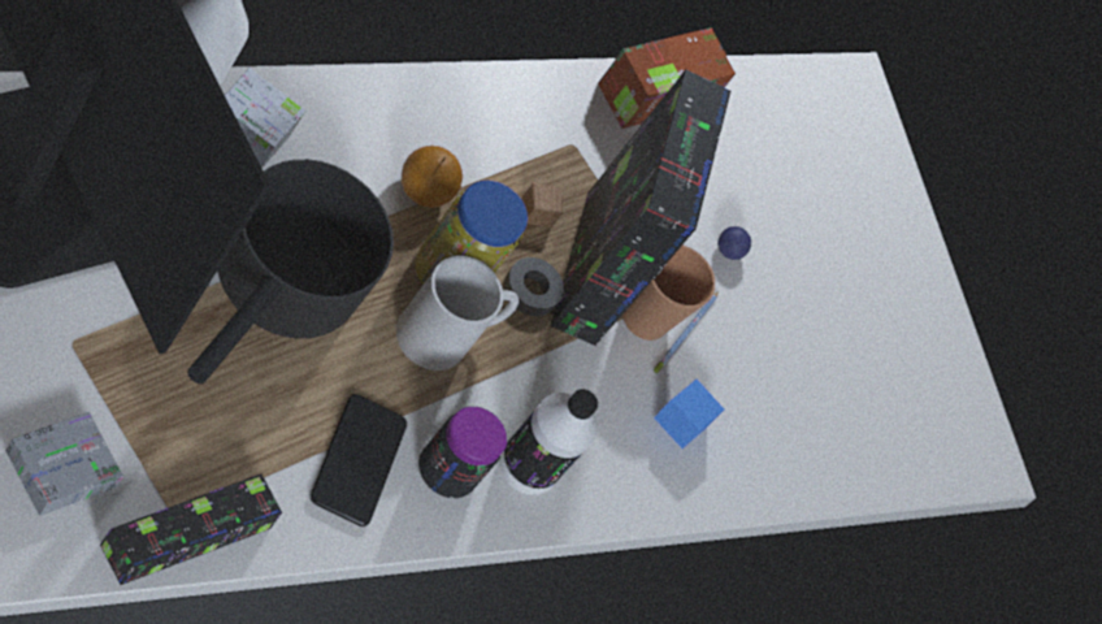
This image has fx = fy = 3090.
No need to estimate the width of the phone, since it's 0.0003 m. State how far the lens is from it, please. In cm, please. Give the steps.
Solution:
0.0003 m can't be right, so I'll go by the picture.
True size ≈ 6.8 cm
Opposite edges: (329, 448), (388, 472)
Size in the image = √((388 - 329)² + (472 - 448)²) = 64 px
Depth = focal length × true size / size in the image = 3090 × 6.8 / 64 = 328.3 cm
